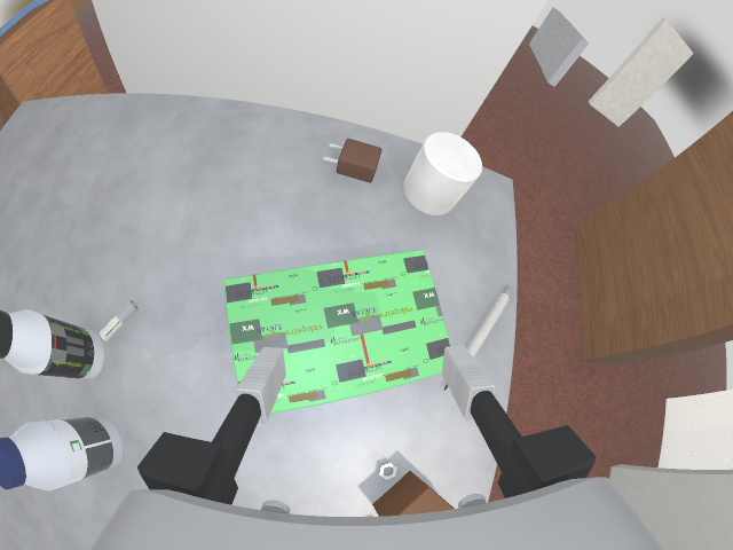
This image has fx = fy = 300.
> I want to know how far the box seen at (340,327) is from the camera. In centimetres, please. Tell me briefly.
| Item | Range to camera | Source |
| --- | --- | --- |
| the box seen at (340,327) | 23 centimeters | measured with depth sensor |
I'll go with the given 23 centimeters.
